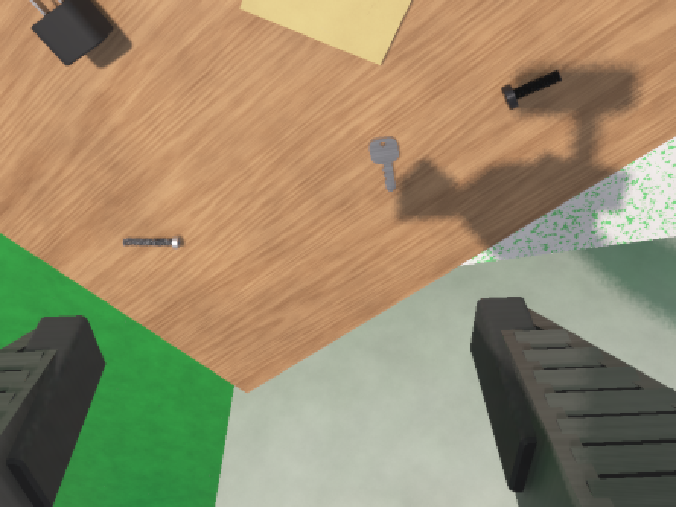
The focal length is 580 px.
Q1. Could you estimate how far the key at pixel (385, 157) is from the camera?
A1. approximately 37.9 centimetres

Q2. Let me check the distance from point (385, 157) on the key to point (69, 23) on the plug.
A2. approximately 20 centimetres

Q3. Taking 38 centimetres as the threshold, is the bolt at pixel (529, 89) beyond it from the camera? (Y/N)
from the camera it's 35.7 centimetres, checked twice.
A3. N

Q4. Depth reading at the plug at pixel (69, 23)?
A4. approximately 30.8 centimetres

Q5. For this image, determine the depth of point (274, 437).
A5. approximately 71.7 centimetres

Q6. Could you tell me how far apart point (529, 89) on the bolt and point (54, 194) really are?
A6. approximately 33.5 centimetres

